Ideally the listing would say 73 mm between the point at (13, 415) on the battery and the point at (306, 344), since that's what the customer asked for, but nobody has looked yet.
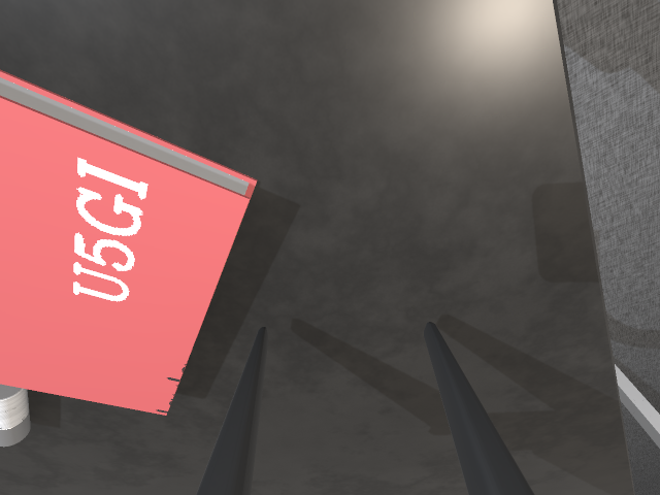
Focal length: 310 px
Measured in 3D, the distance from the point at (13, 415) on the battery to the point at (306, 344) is 147 mm.
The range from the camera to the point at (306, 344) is 142 mm.
